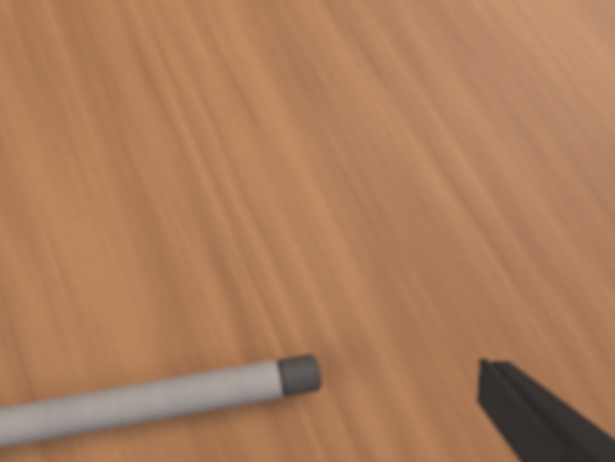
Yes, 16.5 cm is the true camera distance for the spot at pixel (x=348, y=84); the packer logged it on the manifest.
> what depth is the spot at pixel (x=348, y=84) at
Depth: 16.5 cm.
